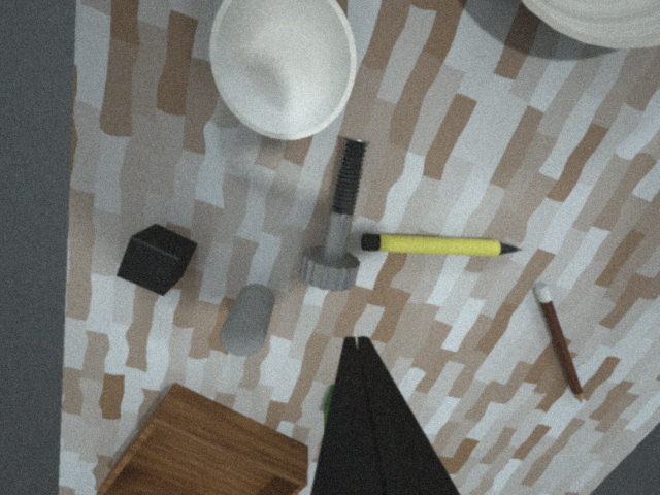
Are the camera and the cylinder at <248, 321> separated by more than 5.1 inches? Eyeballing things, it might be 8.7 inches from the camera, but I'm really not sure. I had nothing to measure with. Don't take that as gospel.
Yes.
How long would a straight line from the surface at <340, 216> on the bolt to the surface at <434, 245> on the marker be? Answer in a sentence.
Measured in 3D, the distance from the surface at <340, 216> on the bolt to the surface at <434, 245> on the marker is 2.9 inches.
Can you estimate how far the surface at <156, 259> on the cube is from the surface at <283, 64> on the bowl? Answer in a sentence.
The surface at <283, 64> on the bowl and the surface at <156, 259> on the cube are 5.3 inches apart.
